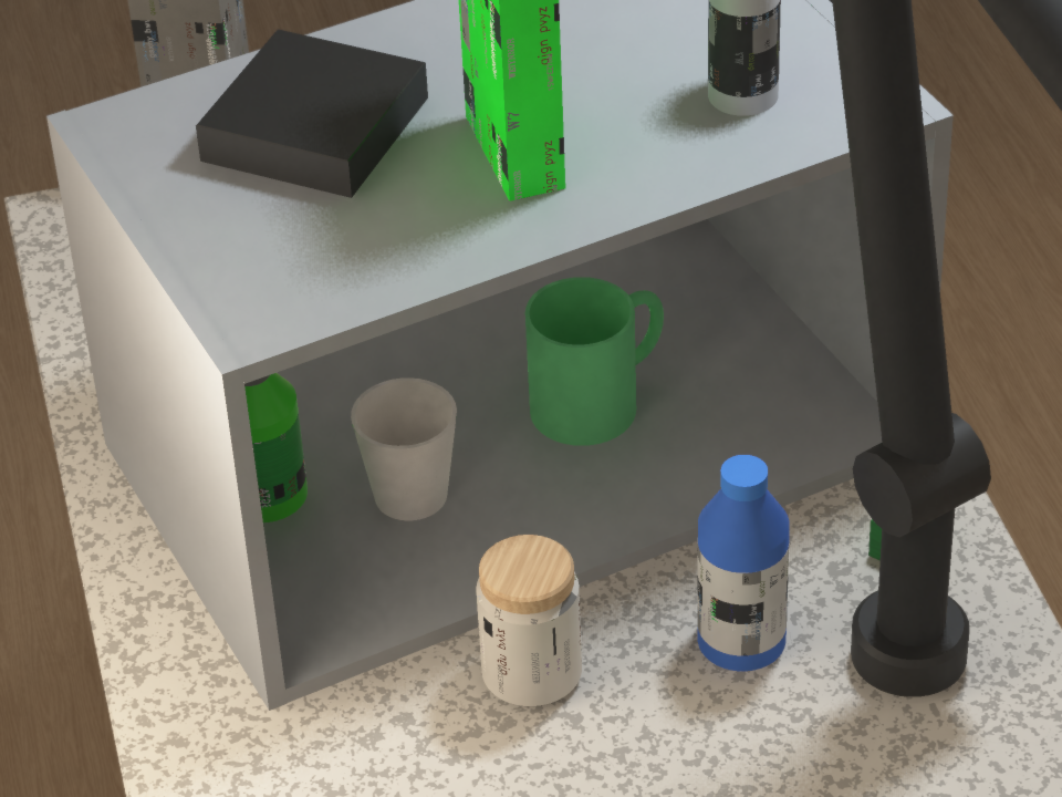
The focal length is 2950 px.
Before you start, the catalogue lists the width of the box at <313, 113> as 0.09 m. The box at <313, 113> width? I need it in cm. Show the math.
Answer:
Actual size: about 9.0 cm (given)
So the width is 9.0 cm.
